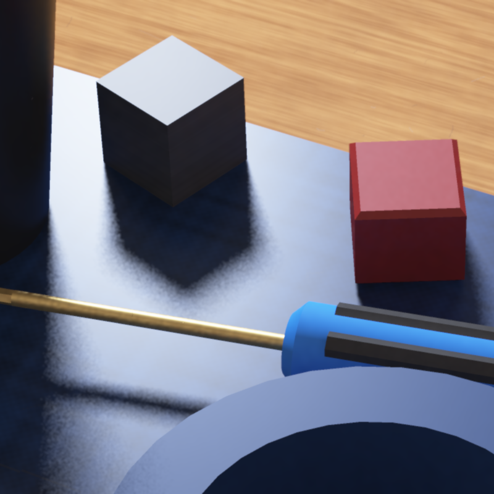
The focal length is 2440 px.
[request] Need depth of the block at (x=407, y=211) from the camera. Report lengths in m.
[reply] 0.546 meters
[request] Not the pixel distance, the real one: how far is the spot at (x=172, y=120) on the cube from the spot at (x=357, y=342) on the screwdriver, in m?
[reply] 0.083 meters
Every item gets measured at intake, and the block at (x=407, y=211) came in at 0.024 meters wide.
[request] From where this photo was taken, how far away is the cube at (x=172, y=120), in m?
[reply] 0.532 meters
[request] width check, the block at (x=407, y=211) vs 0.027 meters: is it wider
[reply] no
